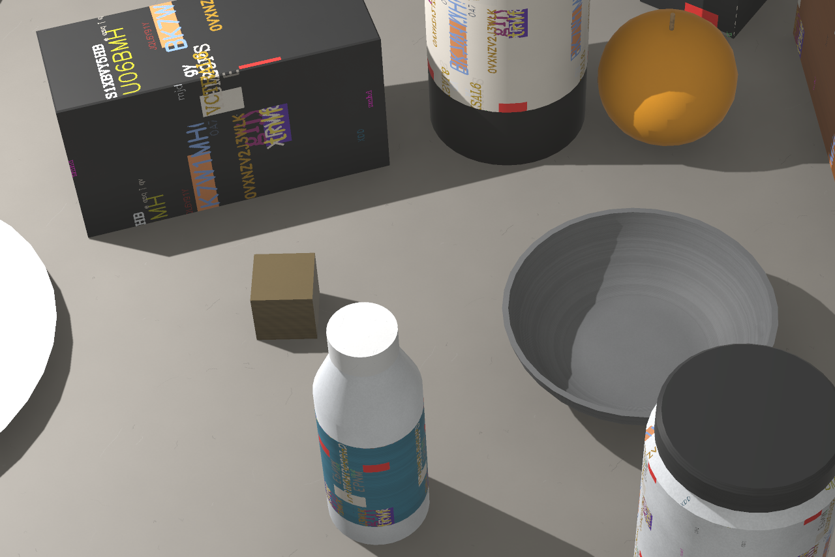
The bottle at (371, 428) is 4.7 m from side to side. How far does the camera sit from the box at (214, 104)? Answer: 92.5 cm
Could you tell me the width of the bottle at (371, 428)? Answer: I think there's been a mix-up: it looks like 4.7 cm, not 4.7 m.
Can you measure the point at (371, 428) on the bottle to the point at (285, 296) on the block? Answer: 14.7 cm
